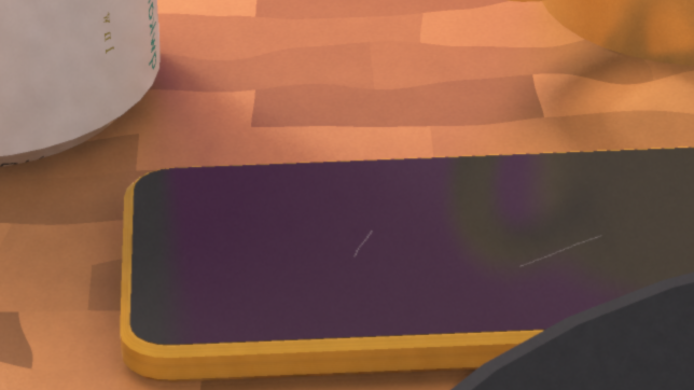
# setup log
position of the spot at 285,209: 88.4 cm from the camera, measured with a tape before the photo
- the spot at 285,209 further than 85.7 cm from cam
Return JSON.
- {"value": true}
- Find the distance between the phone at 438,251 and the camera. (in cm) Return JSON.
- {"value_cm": 86.8}
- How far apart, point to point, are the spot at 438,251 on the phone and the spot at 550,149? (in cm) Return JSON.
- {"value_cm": 6.1}
